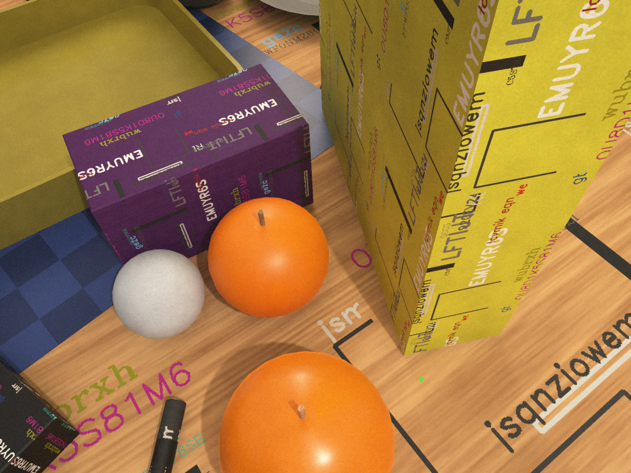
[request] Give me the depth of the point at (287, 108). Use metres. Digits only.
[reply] 0.299
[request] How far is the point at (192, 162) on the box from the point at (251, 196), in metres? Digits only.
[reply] 0.047
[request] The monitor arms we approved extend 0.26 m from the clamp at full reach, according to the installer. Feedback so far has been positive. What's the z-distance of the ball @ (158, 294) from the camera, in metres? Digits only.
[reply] 0.263
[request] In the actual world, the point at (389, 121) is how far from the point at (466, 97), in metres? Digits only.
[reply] 0.08
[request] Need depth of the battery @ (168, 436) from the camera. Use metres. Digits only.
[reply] 0.256
